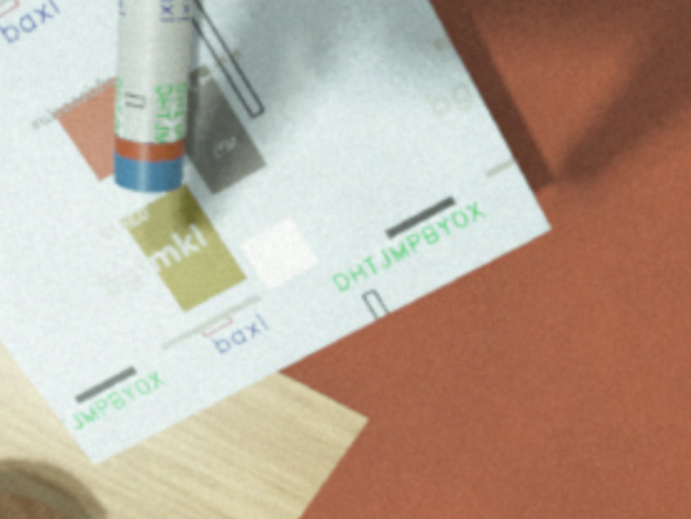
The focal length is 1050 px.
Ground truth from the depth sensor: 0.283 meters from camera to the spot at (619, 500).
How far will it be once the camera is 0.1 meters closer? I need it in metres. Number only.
0.183

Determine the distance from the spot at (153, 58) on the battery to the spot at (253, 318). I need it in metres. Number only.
0.068

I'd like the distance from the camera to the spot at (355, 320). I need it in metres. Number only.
0.243

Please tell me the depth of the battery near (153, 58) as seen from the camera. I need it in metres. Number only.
0.203

